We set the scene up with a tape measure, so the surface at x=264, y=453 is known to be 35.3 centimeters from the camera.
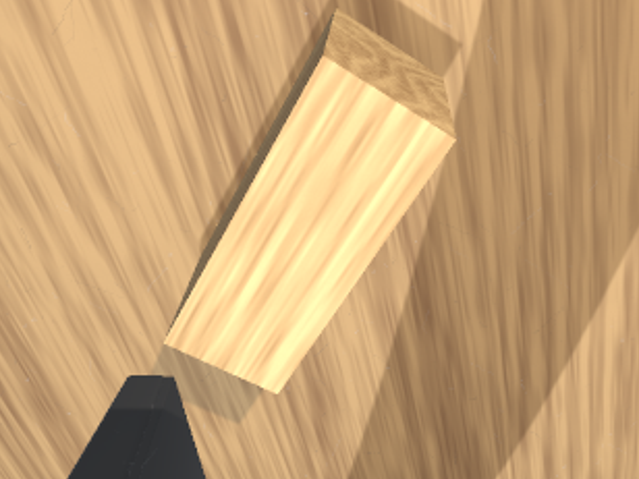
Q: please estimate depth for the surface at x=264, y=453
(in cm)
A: 35.3 centimeters.
